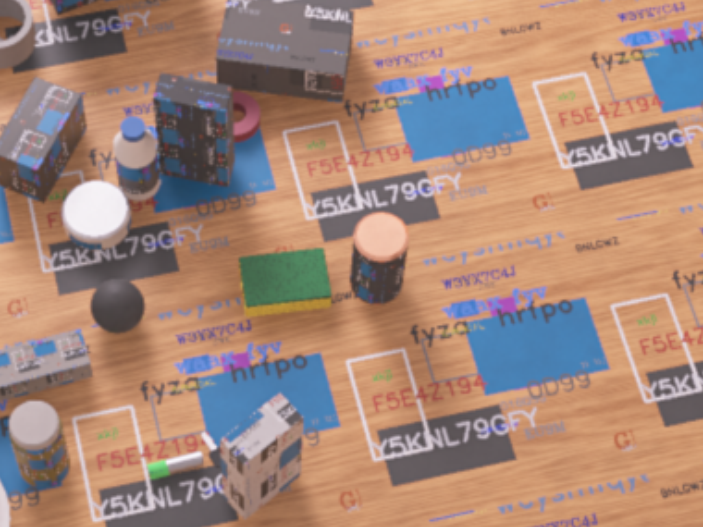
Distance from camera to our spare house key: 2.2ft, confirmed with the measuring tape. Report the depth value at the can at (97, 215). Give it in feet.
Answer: 7.7ft.
